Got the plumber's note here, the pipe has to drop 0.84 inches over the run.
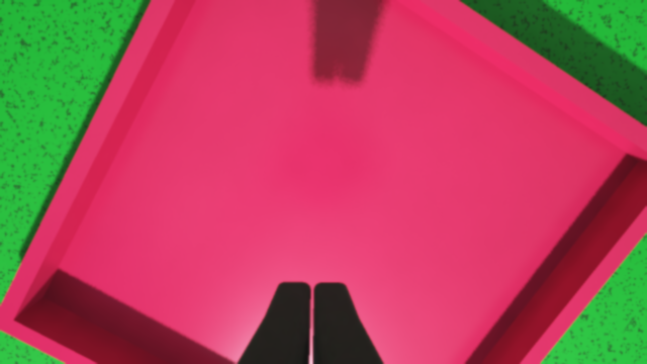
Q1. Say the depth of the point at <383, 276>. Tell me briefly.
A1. Maybe 8 inches.

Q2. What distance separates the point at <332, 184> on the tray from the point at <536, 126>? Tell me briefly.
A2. About 4 inches.

